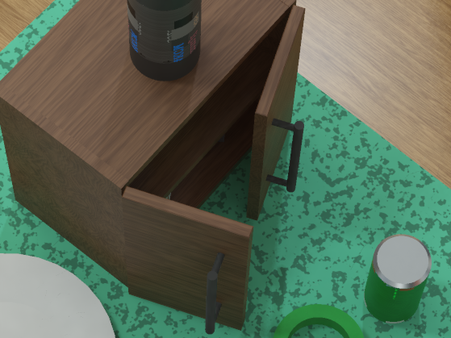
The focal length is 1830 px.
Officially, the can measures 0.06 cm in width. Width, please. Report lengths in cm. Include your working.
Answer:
0.06 cm can't be right, so I'll go by the picture.
Distance ≈ 205.7 cm
Opposite edges: (370, 269), (423, 287)
Size in pixels = √((423 - 370)² + (287 - 269)²) = 56 px
Actual size = distance × size in pixels / focal length = 205.7 × 56 / 1830 = 6.3 cm
